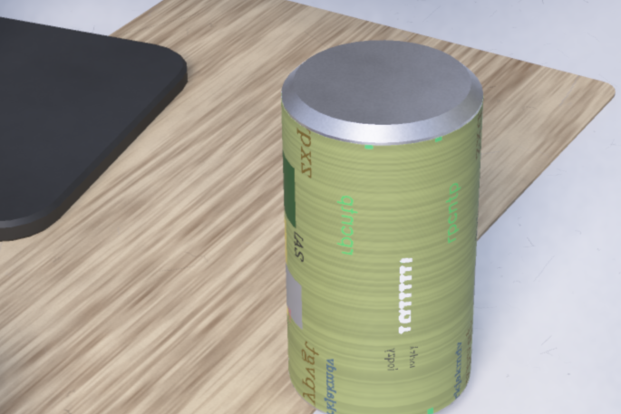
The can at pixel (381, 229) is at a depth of 55 cm.
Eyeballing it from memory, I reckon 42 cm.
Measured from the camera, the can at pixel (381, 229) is 55 cm away.
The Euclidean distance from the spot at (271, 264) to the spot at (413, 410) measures 12 cm.
